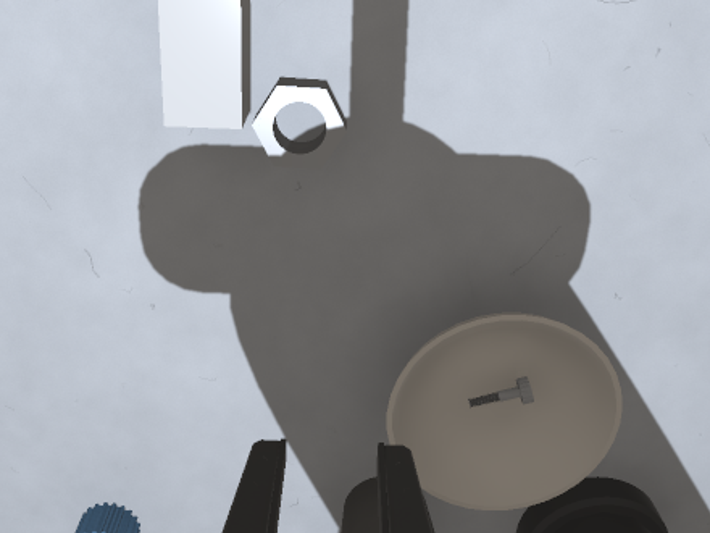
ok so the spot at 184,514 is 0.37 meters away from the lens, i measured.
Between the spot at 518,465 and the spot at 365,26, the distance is 0.205 meters.
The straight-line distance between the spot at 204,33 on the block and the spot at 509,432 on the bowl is 0.222 meters.
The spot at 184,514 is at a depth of 0.37 meters.
